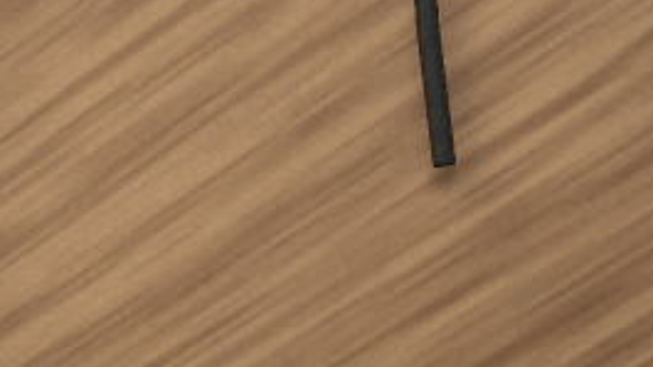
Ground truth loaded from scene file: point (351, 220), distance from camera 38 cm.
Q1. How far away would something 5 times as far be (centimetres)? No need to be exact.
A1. 190 cm

